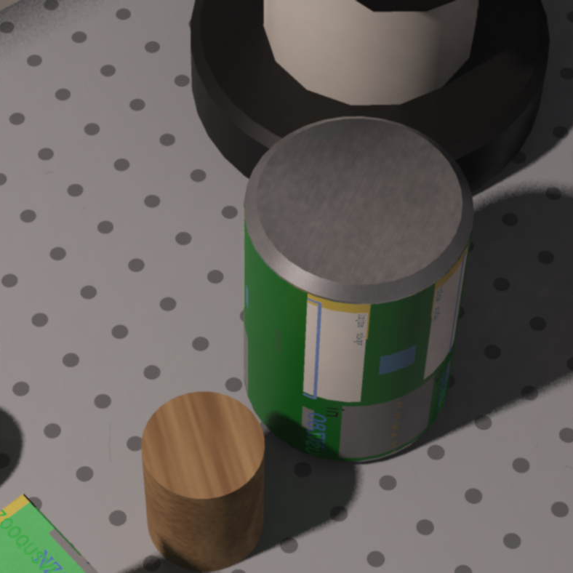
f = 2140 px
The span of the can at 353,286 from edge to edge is 0.072 m.
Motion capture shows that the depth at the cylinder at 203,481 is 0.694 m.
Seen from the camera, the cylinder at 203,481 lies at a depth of 0.694 m.
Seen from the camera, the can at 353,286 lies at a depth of 0.667 m.
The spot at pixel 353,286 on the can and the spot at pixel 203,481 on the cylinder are 0.083 m apart.
